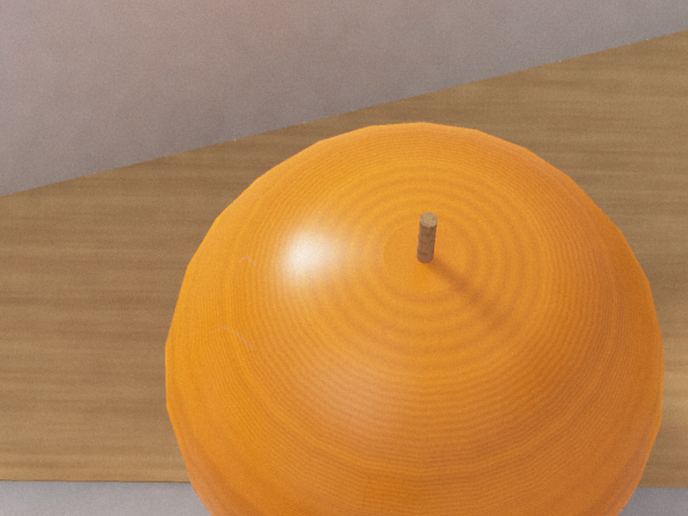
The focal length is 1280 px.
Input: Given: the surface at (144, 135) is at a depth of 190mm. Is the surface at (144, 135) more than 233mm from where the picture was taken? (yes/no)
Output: no
